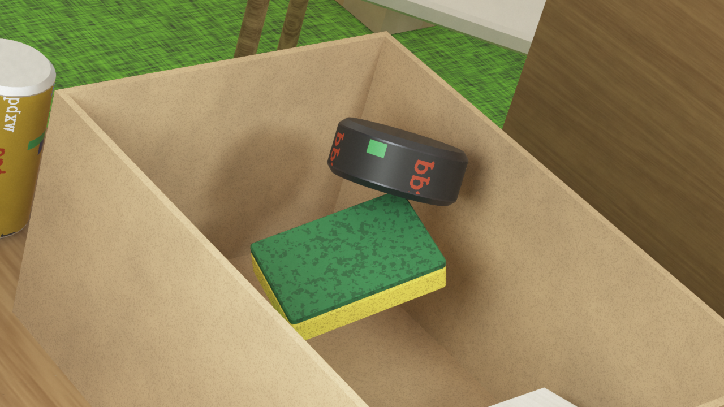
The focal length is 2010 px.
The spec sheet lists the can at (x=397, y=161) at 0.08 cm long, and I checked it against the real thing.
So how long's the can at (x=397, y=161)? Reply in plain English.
It looks closer to 0.08 metres, so I'd double-check that 0.08 cm.
